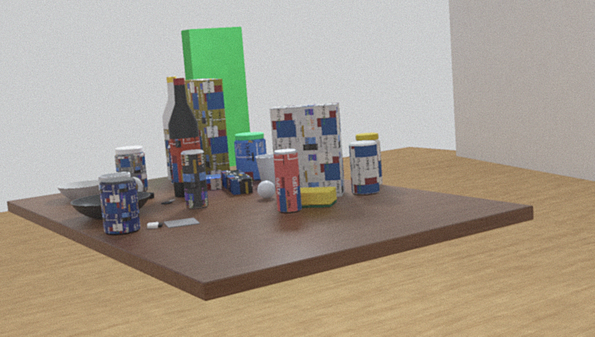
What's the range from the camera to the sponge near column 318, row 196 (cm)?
approximately 181 cm
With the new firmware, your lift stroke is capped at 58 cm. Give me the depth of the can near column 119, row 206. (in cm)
approximately 167 cm
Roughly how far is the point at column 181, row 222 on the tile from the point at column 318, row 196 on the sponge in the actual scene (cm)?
approximately 30 cm
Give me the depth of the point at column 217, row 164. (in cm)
approximately 239 cm
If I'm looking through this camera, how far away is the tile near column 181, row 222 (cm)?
approximately 175 cm
